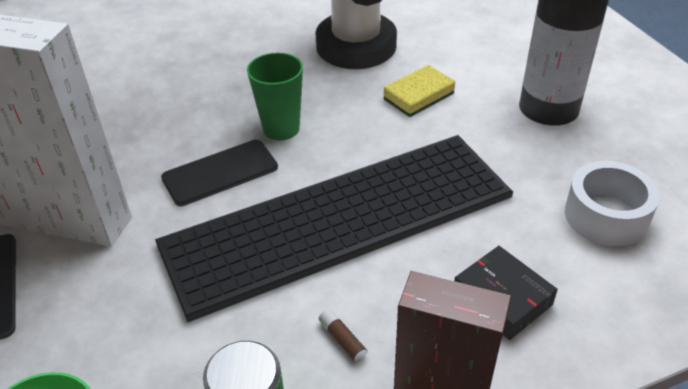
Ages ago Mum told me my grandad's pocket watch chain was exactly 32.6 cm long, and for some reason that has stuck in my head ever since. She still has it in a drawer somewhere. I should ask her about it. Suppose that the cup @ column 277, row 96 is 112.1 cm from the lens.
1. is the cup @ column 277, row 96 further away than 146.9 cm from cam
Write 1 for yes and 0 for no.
0
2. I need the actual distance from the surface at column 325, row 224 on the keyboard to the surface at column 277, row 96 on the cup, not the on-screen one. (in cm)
I get 23.5 cm.
